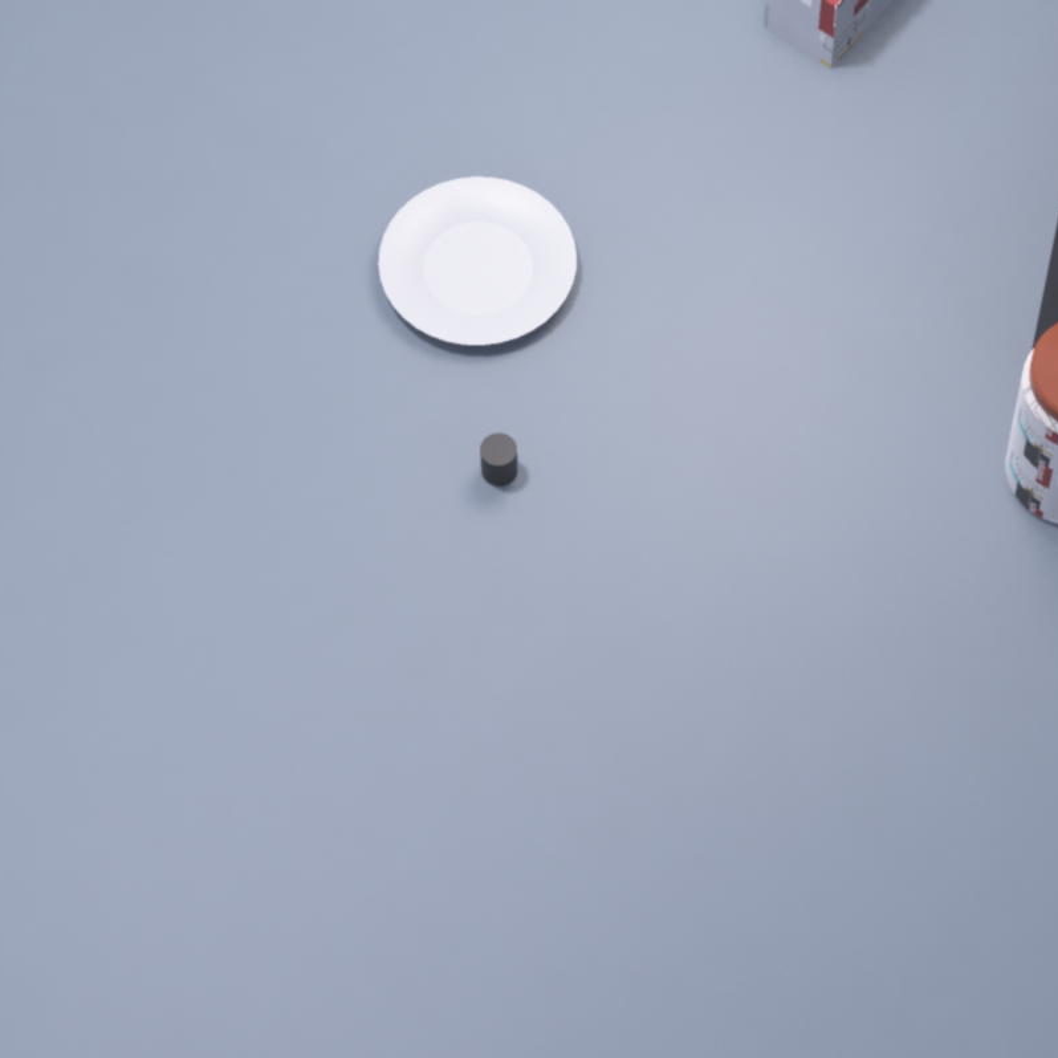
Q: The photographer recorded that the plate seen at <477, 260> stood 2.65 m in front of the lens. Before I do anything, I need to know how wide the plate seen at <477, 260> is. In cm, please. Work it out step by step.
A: Distance ≈ 265.0 cm (from the question)
Endpoints: (379, 261), (576, 261)
Size in the image = 576 - 379 = 197 px
Focal length ≈ 3730 px
True size = distance × size in the image / focal length = 265.0 × 197 / 3730 = 14.0 cm
